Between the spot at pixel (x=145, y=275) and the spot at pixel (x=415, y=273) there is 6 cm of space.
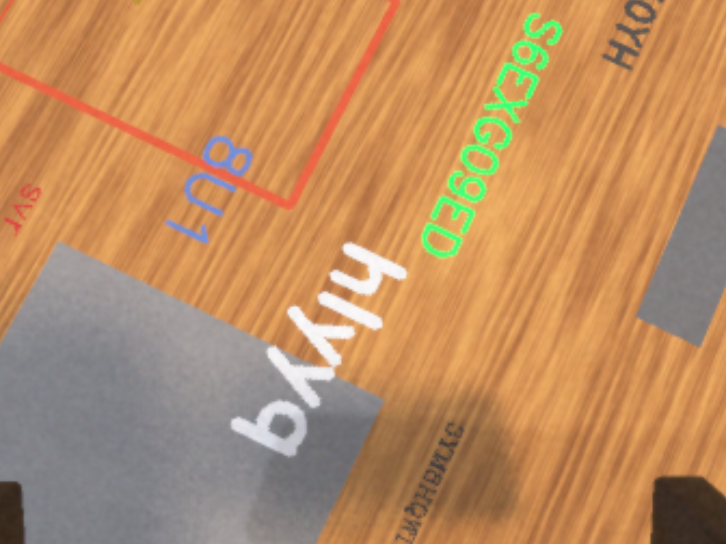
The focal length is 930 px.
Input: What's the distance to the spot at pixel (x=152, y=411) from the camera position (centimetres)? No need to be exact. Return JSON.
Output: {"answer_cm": 20}
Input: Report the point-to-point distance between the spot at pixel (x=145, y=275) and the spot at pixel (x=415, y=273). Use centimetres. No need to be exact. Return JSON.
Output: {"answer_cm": 6}
